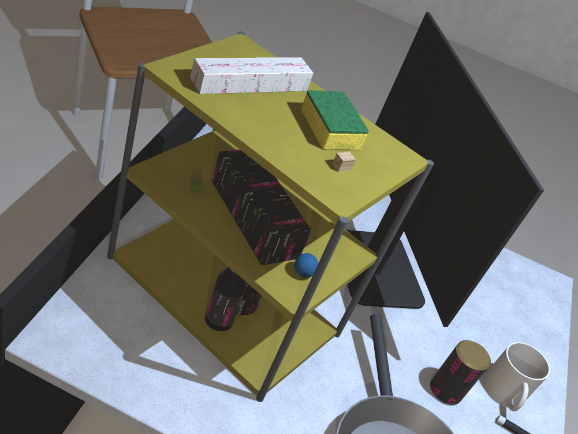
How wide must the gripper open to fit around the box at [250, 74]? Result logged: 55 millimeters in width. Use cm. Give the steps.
Physical size = 5.5 cm (given)
No estimate is needed, so the answer is 5.5 cm.
